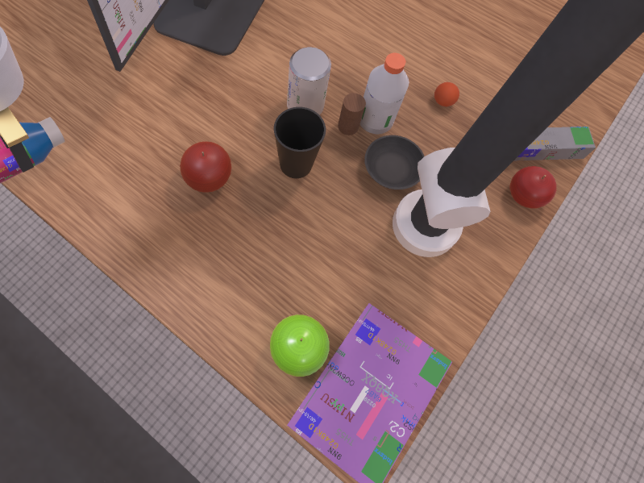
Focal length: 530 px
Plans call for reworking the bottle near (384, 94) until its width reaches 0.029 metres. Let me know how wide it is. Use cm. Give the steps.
Distance from the camera: about 83.8 cm
Edges: (365, 86), (402, 99)
Apparent size = sqrt((402 - 365)^2 + (99 - 86)^2) = 39 px
Actual size = distance from the camera * apparent size / focal length = 83.8 * 39 / 530 = 6.2 cm
